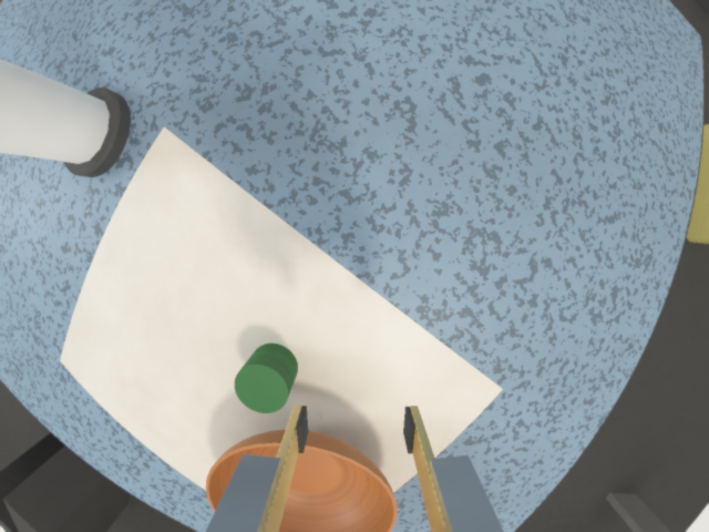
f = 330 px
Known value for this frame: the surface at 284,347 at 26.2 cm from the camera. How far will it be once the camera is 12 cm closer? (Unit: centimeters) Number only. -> 14.2
